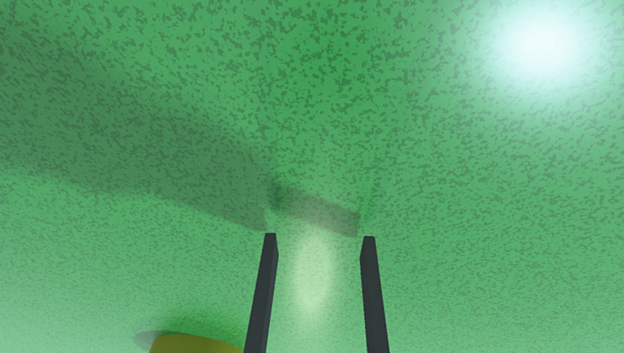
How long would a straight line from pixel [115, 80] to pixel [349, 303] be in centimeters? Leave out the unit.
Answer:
13.9
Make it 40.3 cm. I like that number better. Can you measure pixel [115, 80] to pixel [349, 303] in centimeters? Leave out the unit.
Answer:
13.9
